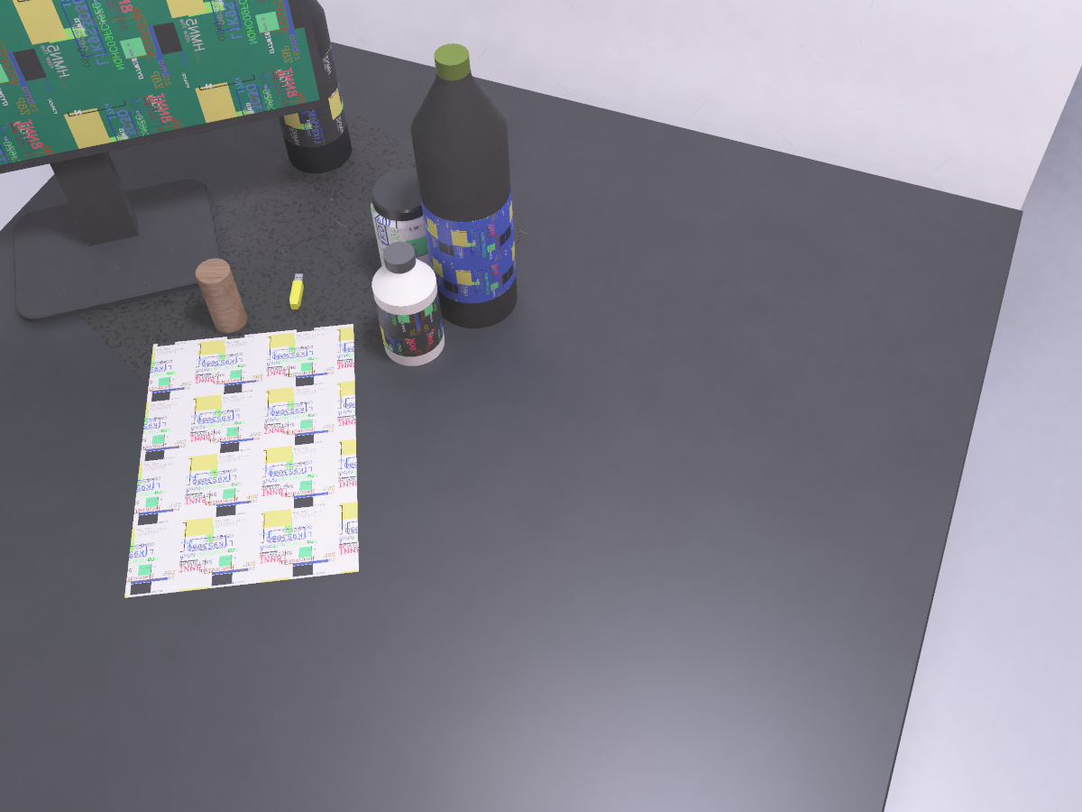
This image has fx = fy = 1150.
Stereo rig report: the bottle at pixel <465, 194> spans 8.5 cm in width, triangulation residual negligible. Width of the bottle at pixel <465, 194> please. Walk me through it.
Real size = 8.5 cm, as given
No estimate is needed, so the answer is 8.5 cm.
